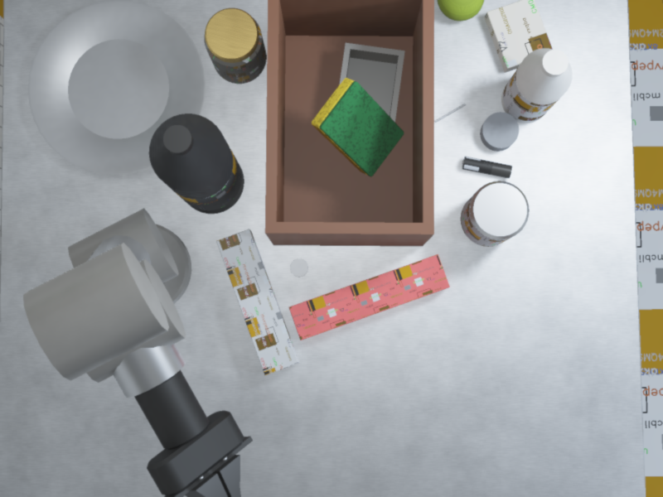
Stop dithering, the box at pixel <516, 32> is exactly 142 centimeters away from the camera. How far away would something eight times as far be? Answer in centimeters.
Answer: 1136 centimeters
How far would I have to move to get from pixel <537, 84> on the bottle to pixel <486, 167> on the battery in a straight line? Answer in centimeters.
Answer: 17 centimeters
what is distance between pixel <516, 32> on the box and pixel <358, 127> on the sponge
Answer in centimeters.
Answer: 27 centimeters
